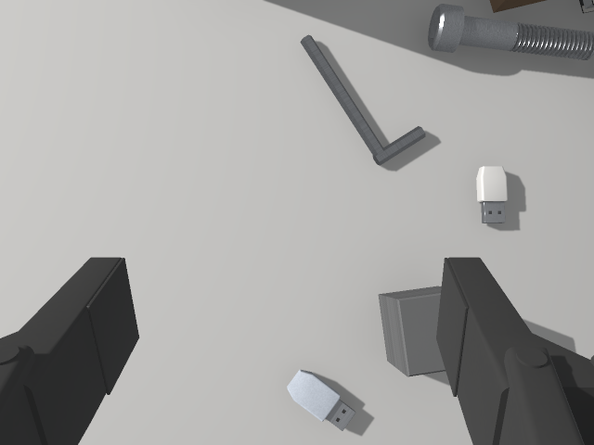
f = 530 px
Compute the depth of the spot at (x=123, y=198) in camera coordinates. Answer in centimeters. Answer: The depth is 29 cm.
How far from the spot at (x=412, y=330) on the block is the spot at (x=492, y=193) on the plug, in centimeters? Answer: About 9.7 cm, straight-line.
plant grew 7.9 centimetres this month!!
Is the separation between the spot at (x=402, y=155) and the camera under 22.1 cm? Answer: no
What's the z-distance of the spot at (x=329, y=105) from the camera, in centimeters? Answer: It's roughly 30 cm from the lens.
